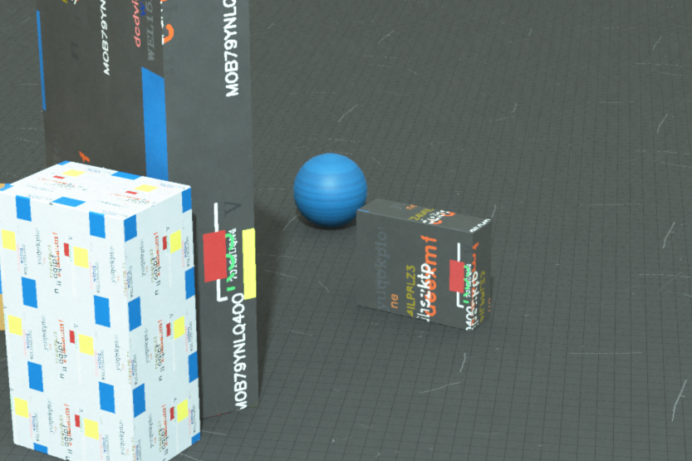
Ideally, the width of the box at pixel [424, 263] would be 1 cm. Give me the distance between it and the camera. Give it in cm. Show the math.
True span ≈ 9.3 cm
Opposite edges: (356, 251), (490, 277)
Apparent span = √((490 - 356)² + (277 - 251)²) = 136 px
Focal length ≈ 1780 px
Distance from the camera = focal length · true span / apparent span = 1780 · 9.3 / 136 = 121.7 cm
